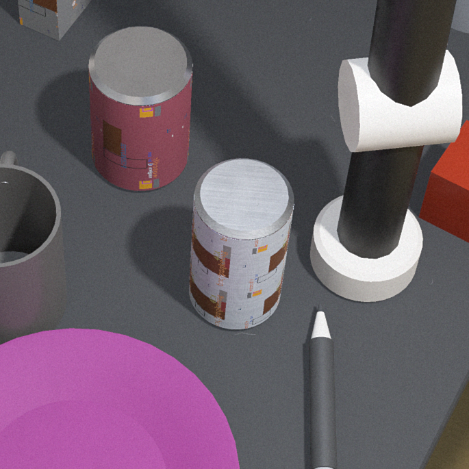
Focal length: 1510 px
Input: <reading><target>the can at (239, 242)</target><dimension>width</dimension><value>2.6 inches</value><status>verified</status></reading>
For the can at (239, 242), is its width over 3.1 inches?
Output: nope
